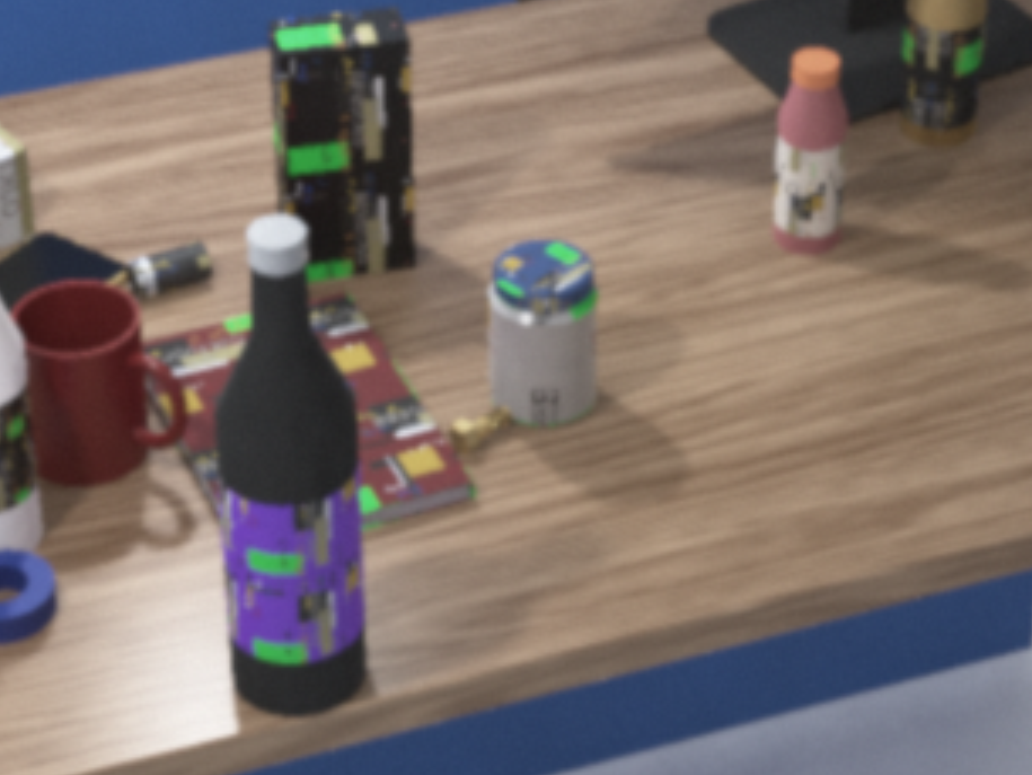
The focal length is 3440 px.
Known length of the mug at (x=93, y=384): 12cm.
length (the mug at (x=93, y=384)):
12cm
